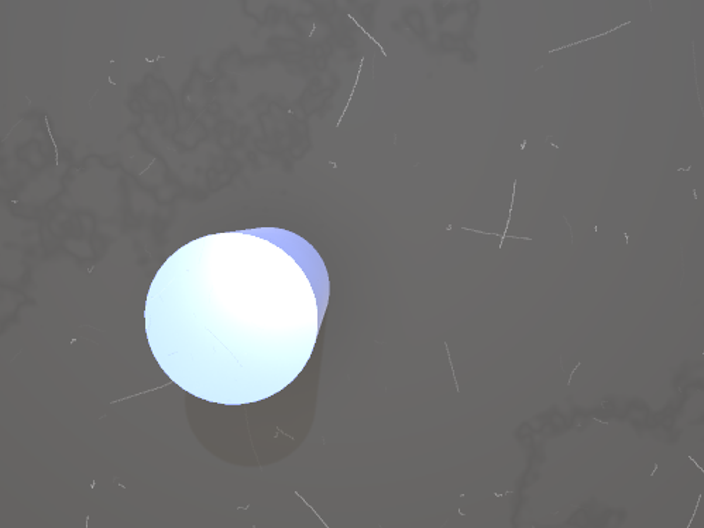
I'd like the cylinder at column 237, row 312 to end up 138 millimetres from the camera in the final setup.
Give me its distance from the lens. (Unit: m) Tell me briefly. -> About 0.172m from the camera.
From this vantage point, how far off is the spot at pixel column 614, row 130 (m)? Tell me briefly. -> Approximately 0.239m.
